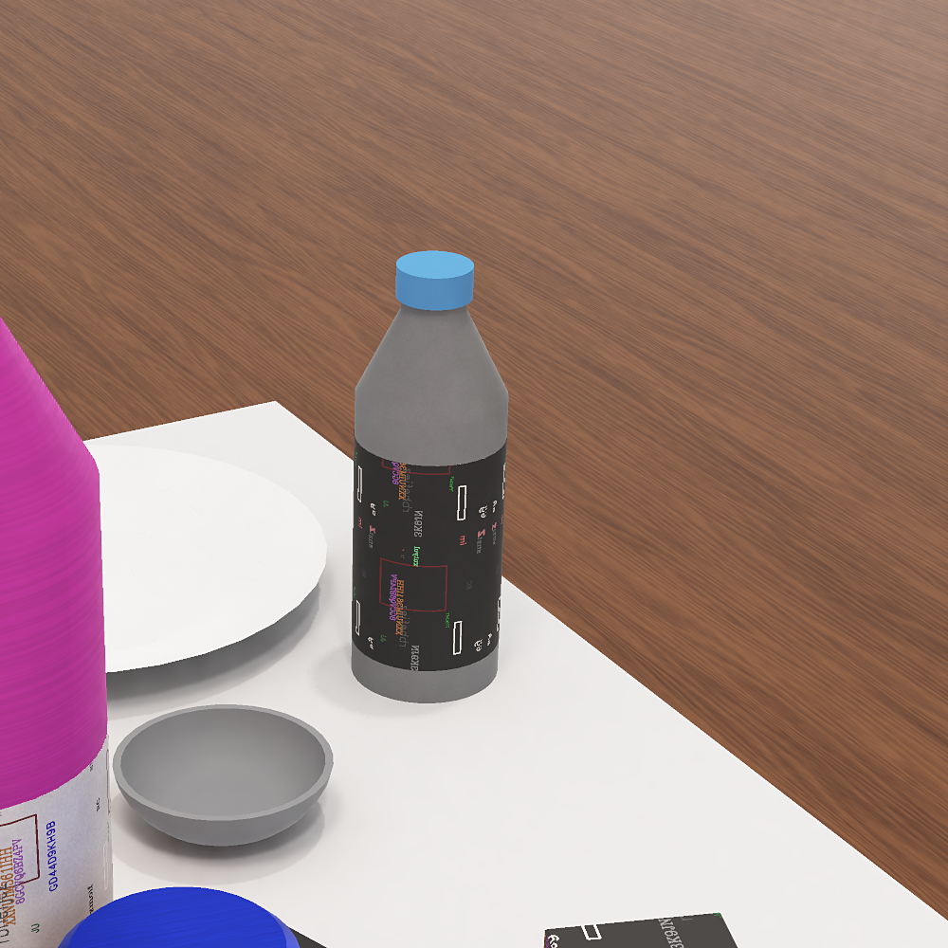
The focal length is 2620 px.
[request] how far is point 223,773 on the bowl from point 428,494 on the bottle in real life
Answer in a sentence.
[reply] The distance from point 428,494 on the bottle to point 223,773 on the bowl is 13.3 cm.
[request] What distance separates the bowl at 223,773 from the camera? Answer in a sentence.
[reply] The bowl at 223,773 has a depth from the camera of 99.5 cm.
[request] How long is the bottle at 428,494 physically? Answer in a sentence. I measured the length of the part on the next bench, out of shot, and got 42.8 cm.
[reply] The span of the bottle at 428,494 along its longest direction is 18.3 cm.
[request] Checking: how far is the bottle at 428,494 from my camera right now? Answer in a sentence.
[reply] In camera coordinates, the bottle at 428,494 has a depth of 101.6 cm.
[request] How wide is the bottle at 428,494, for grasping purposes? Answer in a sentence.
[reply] For the bottle at 428,494, the width is 5.9 cm.
